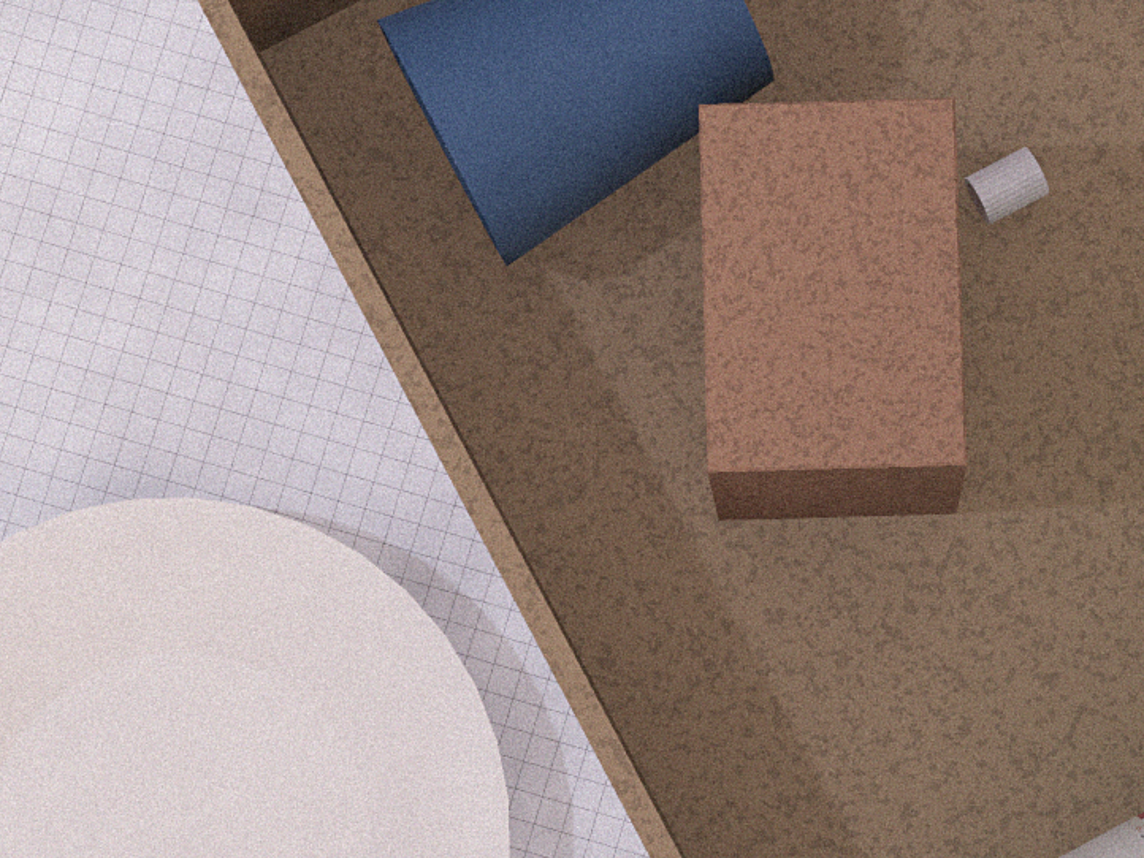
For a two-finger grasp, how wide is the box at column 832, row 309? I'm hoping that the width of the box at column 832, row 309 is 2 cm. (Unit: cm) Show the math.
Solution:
Distance ≈ 90.8 cm
Opposite edges: (704, 312), (961, 305)
Span in pixels = √((961 − 704)² + (312 − 305)²) = 257 px
Focal length ≈ 3480 px
Actual span = distance × span in pixels / focal length = 90.8 × 257 / 3480 = 6.7 cm
